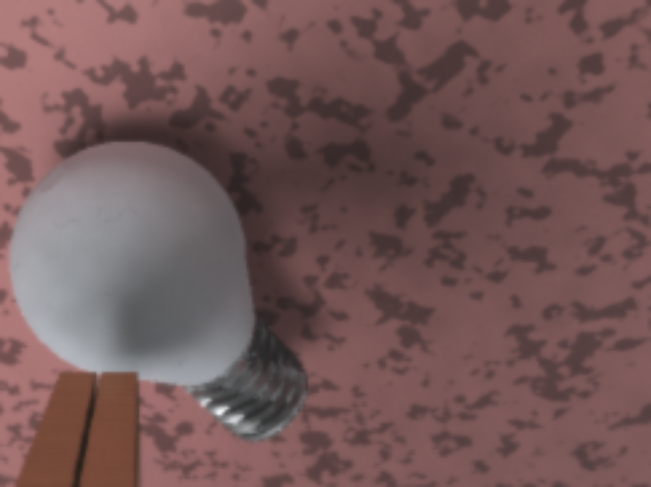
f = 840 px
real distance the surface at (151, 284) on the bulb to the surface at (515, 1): 9.5 centimeters
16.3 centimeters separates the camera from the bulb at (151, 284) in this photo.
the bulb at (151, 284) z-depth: 16.3 centimeters
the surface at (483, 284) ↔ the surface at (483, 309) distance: 0.9 centimeters
